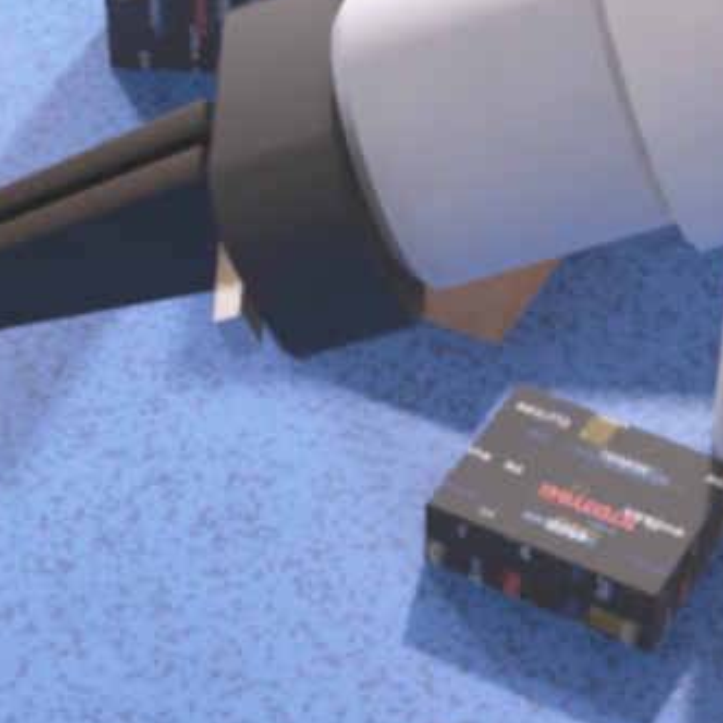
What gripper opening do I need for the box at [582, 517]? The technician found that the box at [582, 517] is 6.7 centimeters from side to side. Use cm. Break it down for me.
Actual span = 6.7 cm (as stated)
Answer: 6.7 cm
